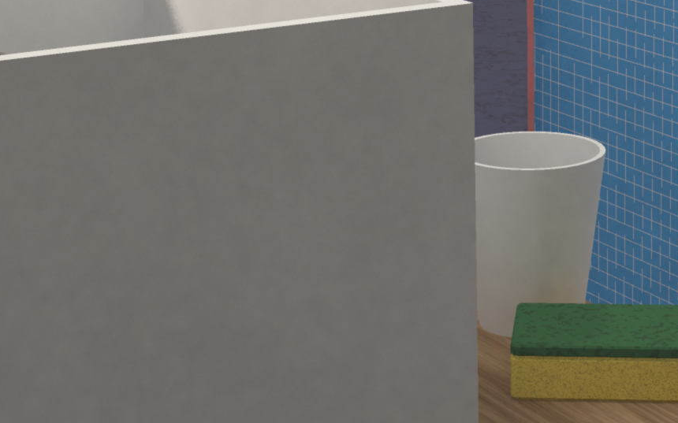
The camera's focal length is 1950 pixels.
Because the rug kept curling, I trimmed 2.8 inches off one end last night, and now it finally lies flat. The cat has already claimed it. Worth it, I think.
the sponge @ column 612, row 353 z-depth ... 38.3 inches.
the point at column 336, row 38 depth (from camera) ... 32.3 inches.
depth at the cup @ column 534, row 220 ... 41.1 inches.
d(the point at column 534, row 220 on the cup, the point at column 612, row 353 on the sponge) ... 4 inches.
